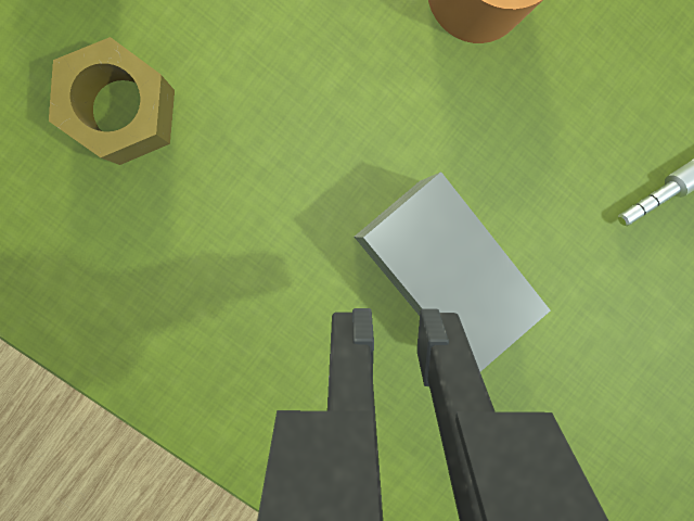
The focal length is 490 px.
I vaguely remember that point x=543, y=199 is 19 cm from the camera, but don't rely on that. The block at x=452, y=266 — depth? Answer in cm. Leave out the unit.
18.6
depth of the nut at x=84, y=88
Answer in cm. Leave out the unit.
18.8
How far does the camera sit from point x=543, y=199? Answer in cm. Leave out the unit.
22.1
